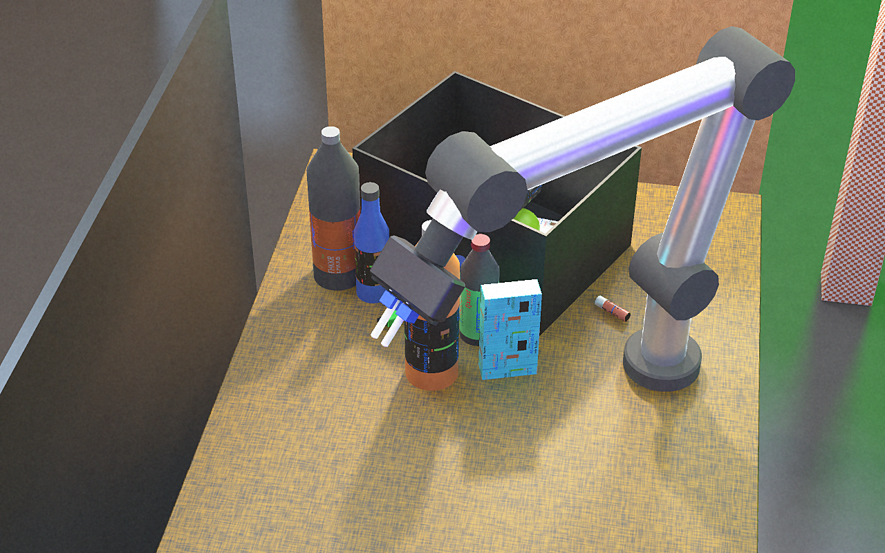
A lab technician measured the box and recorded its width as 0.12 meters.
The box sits 3 meters from the camera.
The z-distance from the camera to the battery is 3.22 meters.
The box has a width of 0.12 meters.
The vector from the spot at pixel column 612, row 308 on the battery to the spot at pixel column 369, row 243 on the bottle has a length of 0.54 meters.
